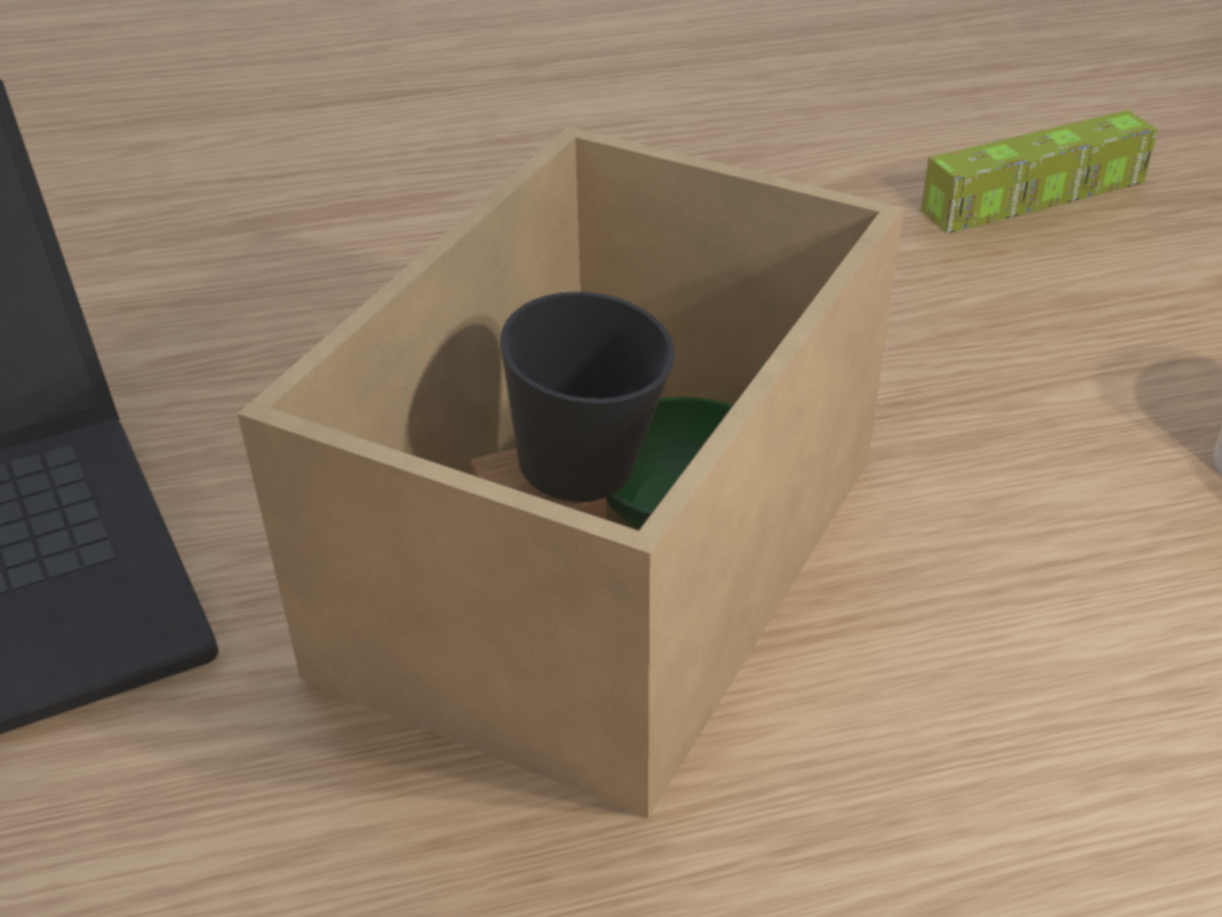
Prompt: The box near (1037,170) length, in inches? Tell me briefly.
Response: It's 7.5 inches long.

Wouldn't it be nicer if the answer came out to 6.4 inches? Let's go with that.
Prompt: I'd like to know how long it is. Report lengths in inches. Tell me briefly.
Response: 7.5 inches or so.

